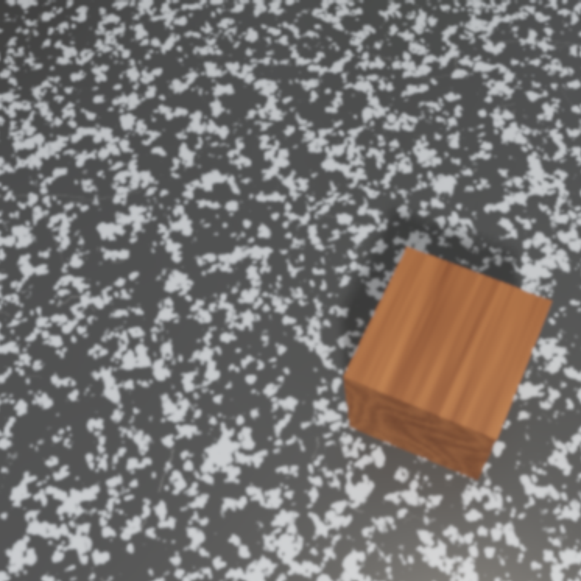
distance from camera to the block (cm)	22.3
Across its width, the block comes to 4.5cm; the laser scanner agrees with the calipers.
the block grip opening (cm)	4.5
